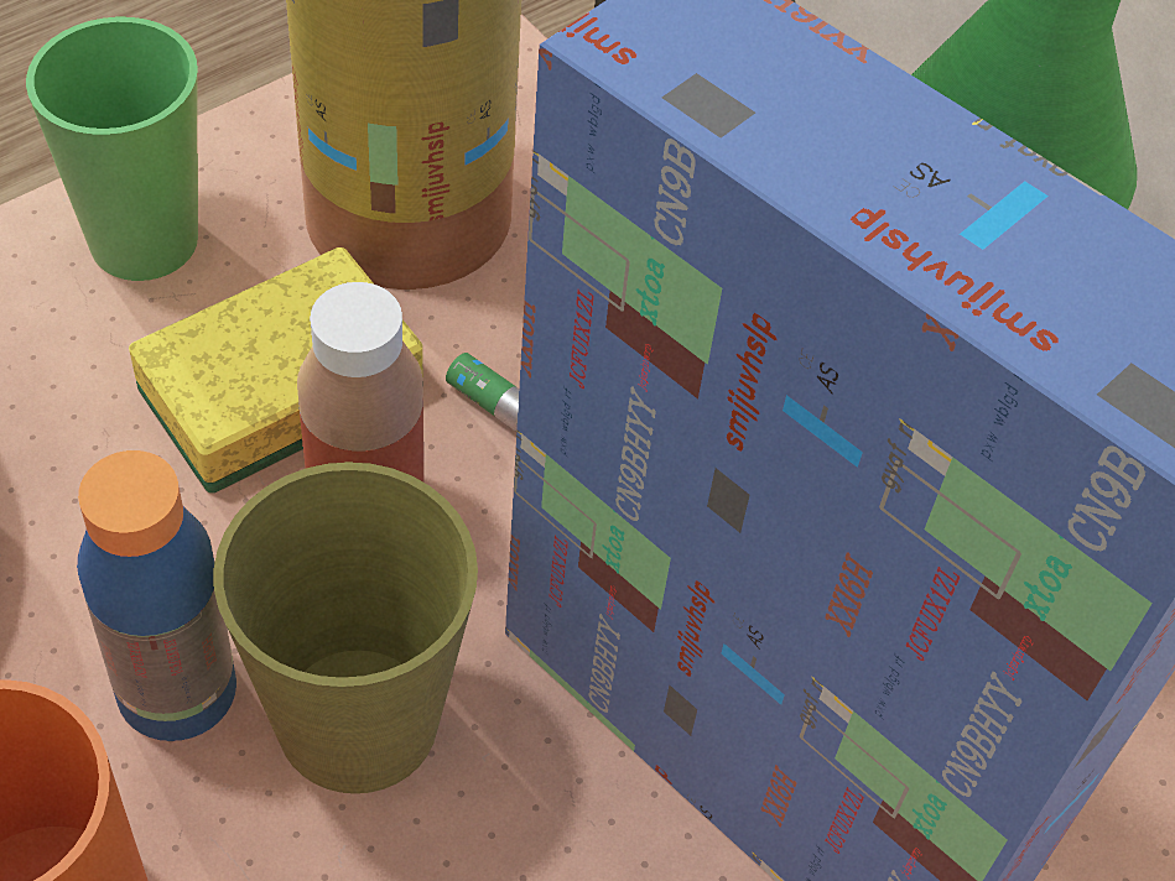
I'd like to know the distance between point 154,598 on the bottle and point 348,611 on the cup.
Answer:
9.1 cm
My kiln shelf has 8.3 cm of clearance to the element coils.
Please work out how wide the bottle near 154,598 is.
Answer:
3.9 cm
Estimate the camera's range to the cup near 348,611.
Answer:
62.5 cm
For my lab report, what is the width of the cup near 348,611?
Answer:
7.6 cm
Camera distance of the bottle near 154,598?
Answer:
55.5 cm
